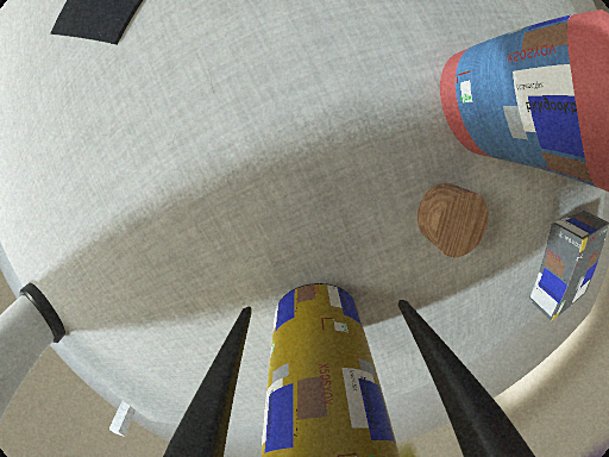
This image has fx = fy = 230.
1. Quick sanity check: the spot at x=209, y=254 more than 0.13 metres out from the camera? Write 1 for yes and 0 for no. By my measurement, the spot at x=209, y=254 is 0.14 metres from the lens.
1.
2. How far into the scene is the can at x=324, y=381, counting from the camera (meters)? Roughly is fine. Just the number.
0.08
